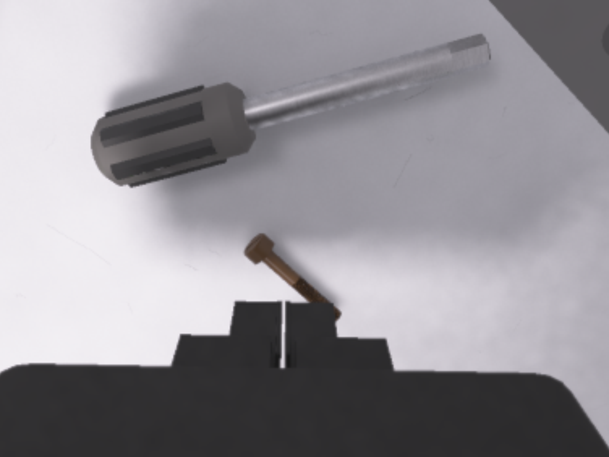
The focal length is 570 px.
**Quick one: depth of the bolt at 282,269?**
18.4cm

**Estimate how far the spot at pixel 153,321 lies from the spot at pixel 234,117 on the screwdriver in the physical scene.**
8.7cm

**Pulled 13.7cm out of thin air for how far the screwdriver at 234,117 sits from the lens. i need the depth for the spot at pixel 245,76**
16.4cm

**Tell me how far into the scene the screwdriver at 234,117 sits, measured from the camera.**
14.9cm

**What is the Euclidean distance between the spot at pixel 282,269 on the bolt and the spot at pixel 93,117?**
7.5cm

